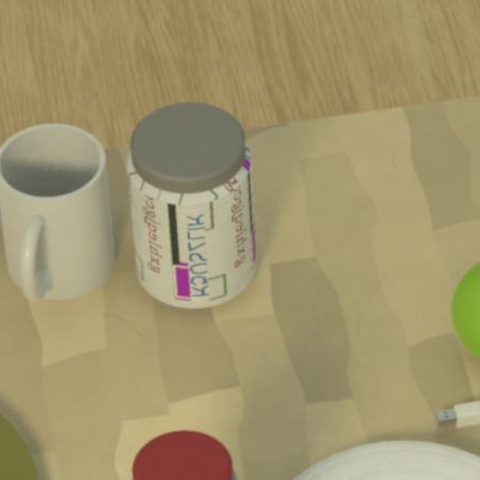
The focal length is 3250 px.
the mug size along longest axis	0.12 m.
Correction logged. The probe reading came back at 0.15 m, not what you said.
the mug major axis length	0.15 m.
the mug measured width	0.09 m.
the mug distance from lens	2.7 m.
